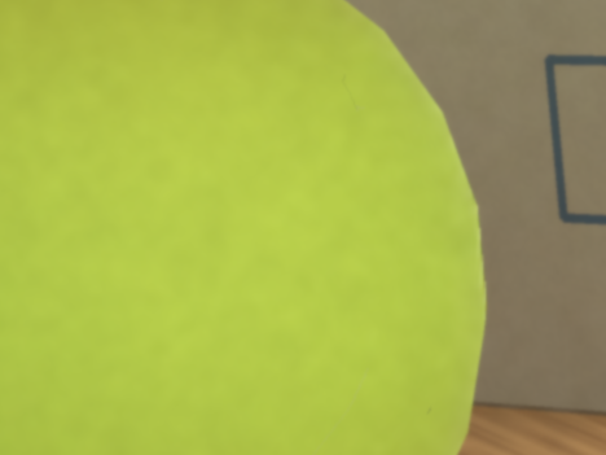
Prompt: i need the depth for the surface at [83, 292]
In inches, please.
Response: 13.2 inches

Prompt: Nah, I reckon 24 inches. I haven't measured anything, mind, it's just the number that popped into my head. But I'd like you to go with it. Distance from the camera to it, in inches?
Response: 13.2 inches

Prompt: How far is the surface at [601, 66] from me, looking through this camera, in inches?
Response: 17.1 inches

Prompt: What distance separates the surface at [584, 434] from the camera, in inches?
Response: 17.3 inches

